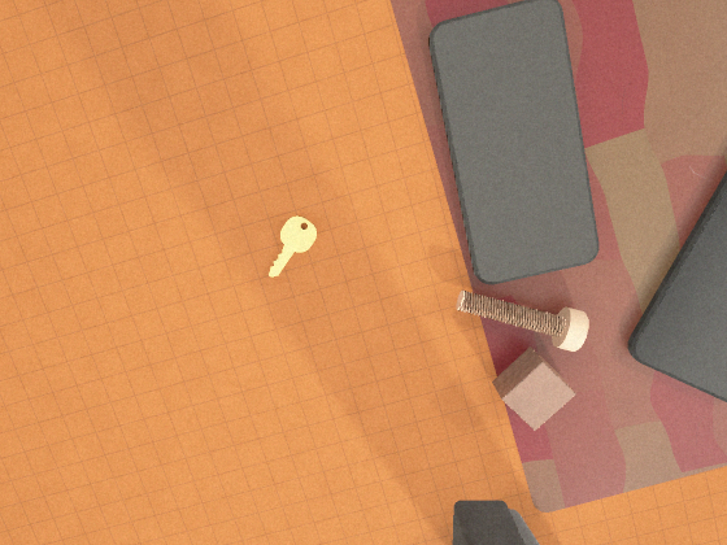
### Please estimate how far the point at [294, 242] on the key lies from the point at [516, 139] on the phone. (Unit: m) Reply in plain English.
My estimate is 0.13m.

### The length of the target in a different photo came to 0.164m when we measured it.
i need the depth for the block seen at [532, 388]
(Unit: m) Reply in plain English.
I'd estimate 0.365m.

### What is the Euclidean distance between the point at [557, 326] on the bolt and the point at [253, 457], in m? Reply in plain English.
It comes to 0.192m.

